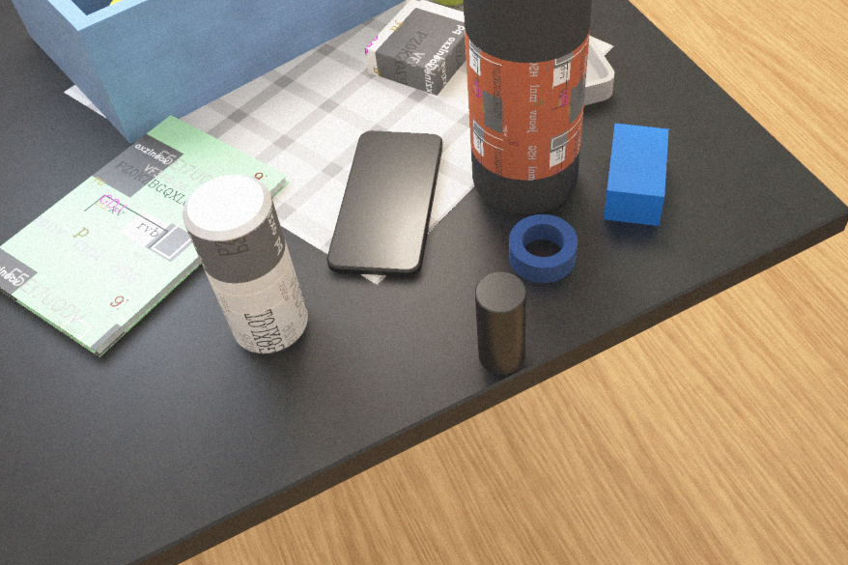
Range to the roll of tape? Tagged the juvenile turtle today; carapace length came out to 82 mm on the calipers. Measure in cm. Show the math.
Physical size ≈ 5.0 cm
Edge pixels: (509, 248), (576, 248)
Size in the image = 576 - 509 = 67 px
Focal length ≈ 880 px
Distance from the camera = focal length · physical size / size in the image = 880 · 5.0 / 67 = 65.7 cm
